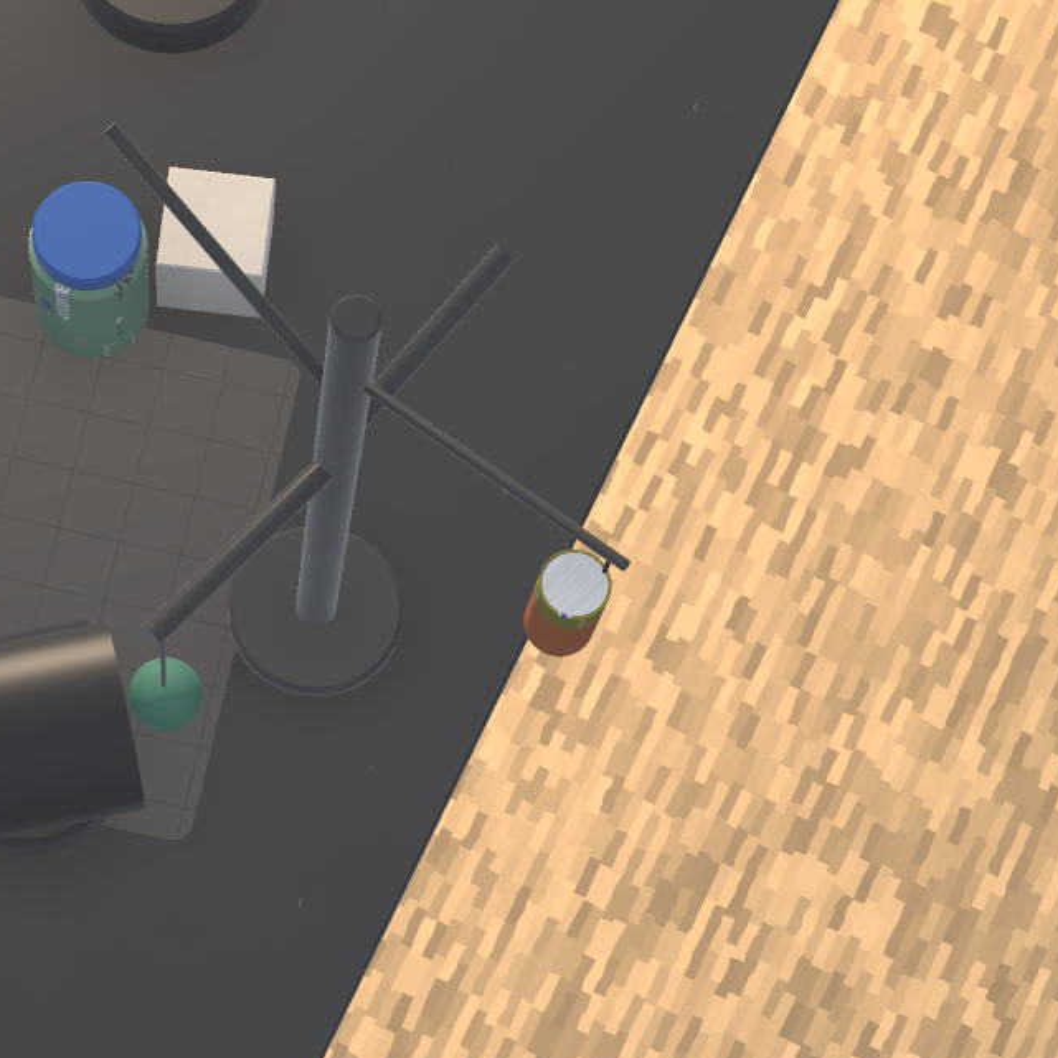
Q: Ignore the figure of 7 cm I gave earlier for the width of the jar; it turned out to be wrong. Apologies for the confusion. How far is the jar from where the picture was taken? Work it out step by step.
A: Actual size ≈ 6.7 cm
Edges: (32, 269), (147, 269)
Size in the image = 147 − 32 = 115 px
Focal length ≈ 3010 px
Depth = focal length × actual size / size in the image = 3010 × 6.7 / 115 = 175.4 cm
